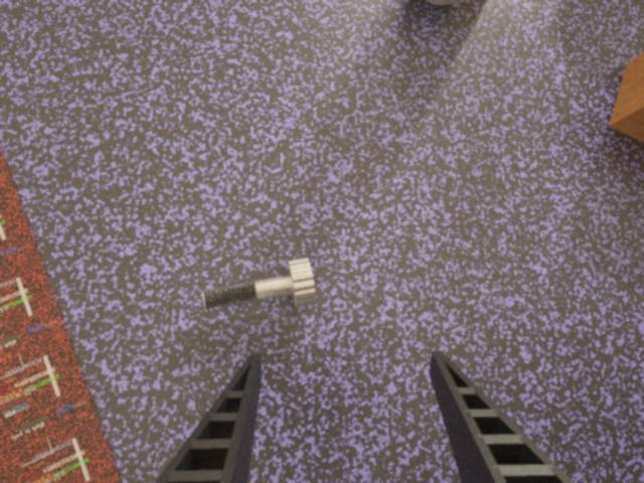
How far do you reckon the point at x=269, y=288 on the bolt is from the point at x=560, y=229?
about 0.178 meters
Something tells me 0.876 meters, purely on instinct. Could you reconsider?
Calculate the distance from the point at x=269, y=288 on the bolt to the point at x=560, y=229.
about 0.178 meters
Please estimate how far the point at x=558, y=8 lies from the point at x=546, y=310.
about 0.206 meters
